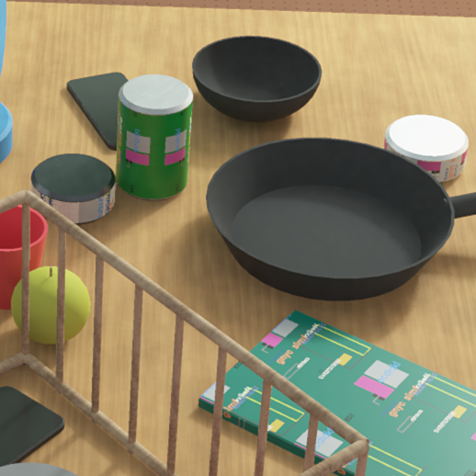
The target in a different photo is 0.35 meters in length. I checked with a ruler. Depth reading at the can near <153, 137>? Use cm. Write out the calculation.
True size ≈ 12.6 cm
Endpoints: (149, 199), (157, 74)
Size in pixels = √((157 - 149)² + (199 - 74)²) = 125 px
Focal length ≈ 1940 px
Distance = focal length · true size / size in pixels = 1940 · 12.6 / 125 = 195.6 cm
